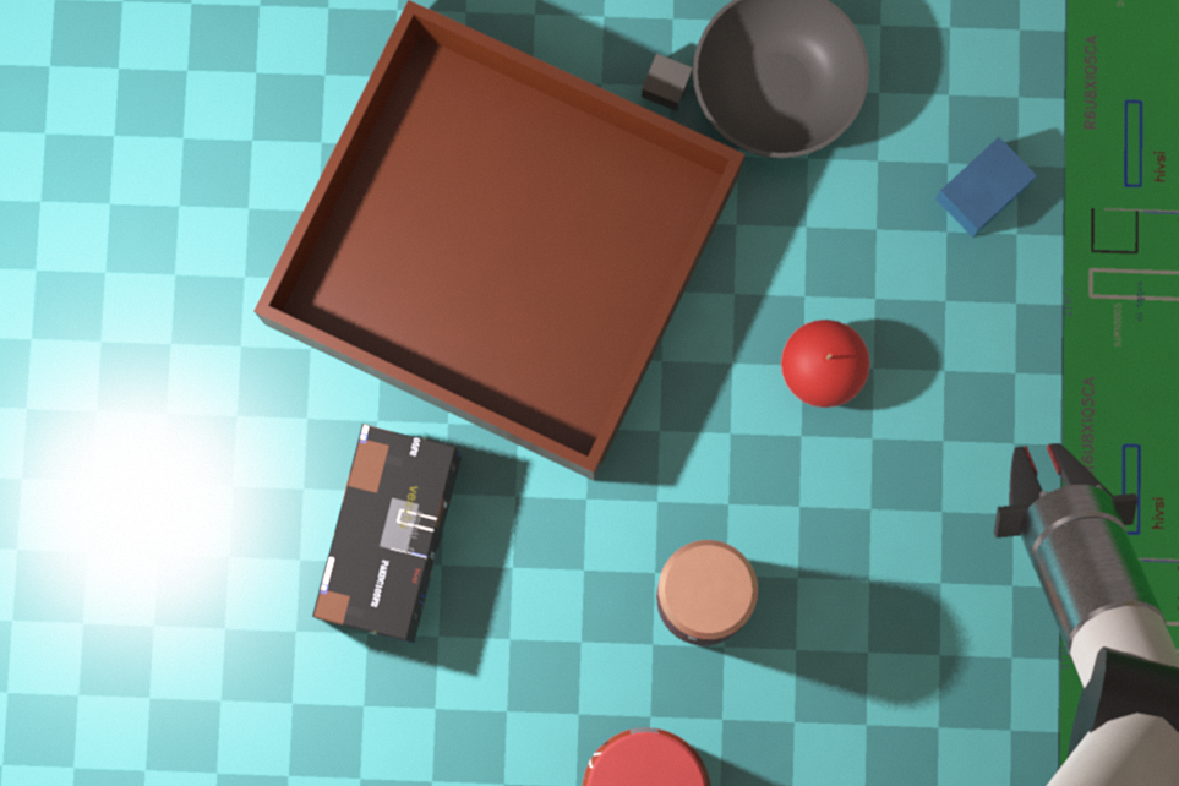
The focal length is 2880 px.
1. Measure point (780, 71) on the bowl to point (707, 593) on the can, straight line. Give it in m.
Approximately 0.41 meters
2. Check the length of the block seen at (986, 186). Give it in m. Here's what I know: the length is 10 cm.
0.1 meters
